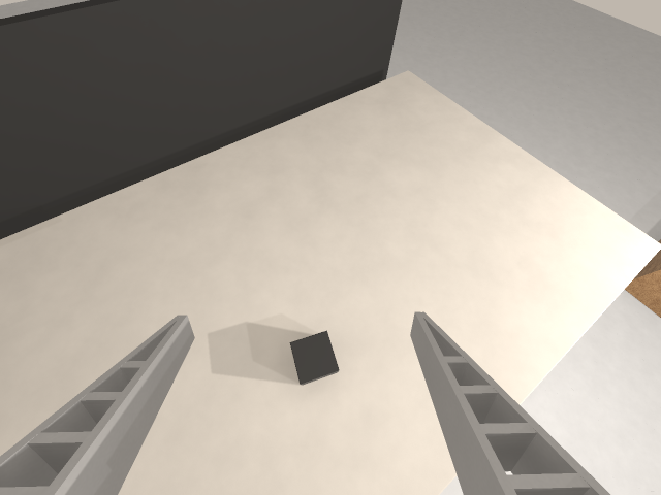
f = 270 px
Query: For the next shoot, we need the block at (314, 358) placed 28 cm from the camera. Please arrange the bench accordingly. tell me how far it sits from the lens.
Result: About 30.5 cm.
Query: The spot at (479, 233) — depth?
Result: Maybe 44.7 cm.
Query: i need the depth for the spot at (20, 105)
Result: 37.9 cm from the camera.
